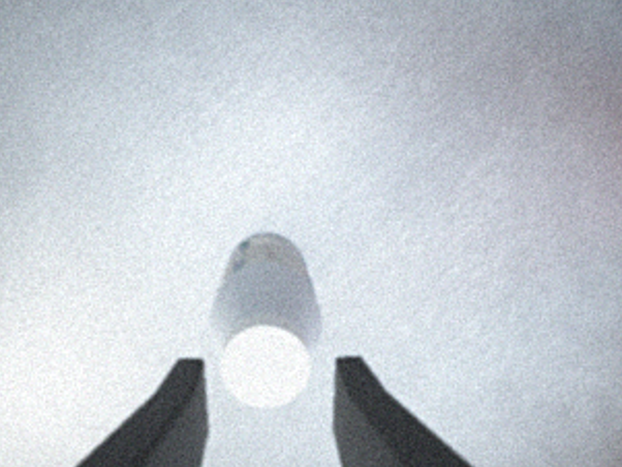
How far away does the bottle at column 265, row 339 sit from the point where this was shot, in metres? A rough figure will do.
0.16
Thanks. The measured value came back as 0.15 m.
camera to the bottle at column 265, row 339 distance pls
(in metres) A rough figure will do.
0.15
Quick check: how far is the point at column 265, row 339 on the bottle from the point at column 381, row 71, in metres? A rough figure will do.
0.18
